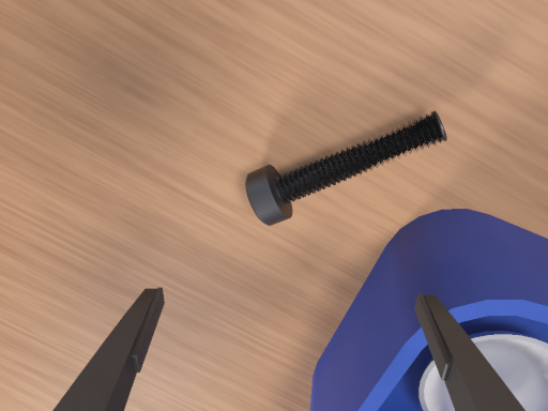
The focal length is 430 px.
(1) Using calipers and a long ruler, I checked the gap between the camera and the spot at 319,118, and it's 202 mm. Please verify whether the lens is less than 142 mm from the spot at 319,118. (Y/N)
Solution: N
